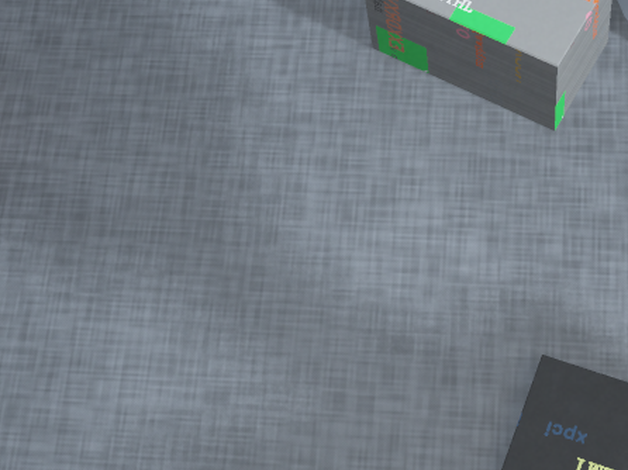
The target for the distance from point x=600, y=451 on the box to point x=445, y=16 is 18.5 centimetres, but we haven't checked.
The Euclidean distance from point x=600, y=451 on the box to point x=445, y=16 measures 24.9 centimetres.
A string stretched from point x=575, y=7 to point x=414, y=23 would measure 9.2 centimetres.
